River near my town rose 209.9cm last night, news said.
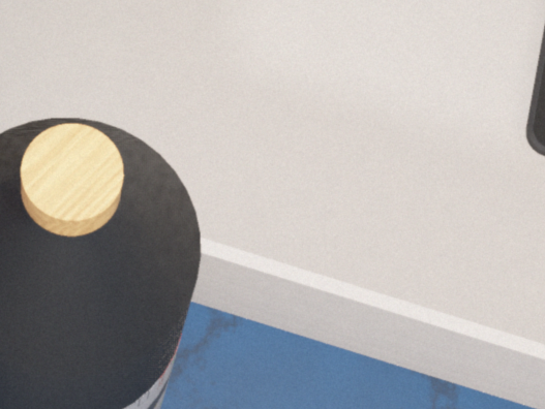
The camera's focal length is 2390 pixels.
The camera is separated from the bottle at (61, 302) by 73.8cm.
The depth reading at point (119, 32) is 104.5cm.
